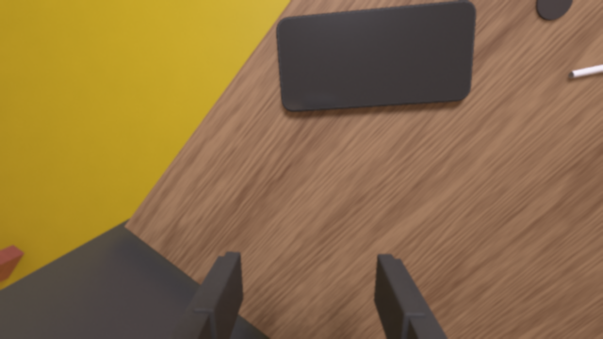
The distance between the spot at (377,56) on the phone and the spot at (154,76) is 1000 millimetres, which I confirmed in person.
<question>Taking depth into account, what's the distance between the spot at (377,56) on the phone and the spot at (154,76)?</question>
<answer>1000 millimetres.</answer>
